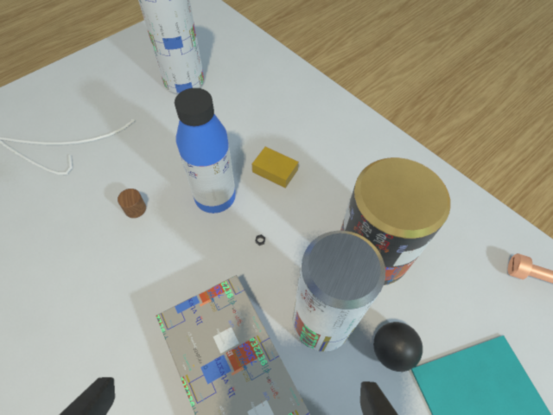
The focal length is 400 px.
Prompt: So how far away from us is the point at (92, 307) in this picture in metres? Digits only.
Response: 0.367

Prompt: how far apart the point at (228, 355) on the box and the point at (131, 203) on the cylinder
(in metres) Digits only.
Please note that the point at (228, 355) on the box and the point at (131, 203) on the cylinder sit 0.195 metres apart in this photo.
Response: 0.195

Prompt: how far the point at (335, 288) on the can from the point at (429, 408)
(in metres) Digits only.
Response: 0.181

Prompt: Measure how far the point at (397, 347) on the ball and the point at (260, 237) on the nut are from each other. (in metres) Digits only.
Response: 0.176

